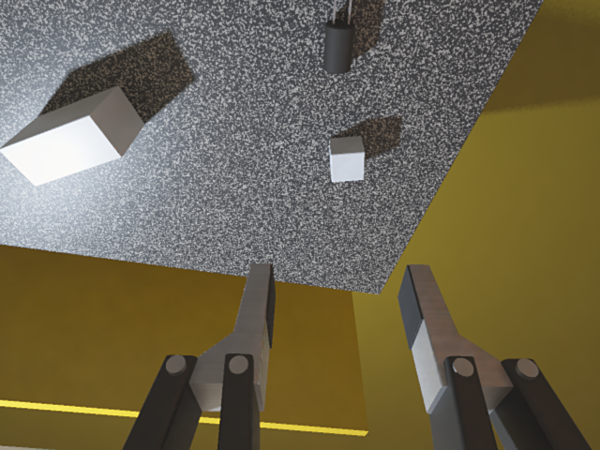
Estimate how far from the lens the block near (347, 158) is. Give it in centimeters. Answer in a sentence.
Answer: The camera sees the block near (347, 158) at a depth of 38.1 cm.
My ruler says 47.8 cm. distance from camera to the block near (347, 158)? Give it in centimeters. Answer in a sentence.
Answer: The z-distance from the camera to the block near (347, 158) is 47.8 cm.
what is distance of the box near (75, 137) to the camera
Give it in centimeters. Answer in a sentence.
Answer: Relative to the camera, the box near (75, 137) sits at a depth of 41.5 cm.
